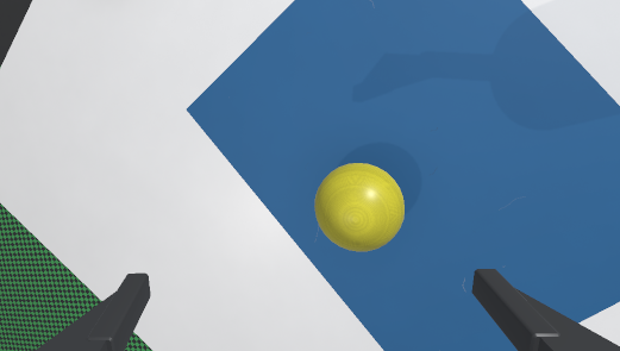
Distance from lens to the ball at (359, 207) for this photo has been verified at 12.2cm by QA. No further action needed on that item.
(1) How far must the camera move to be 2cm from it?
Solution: 10.2cm
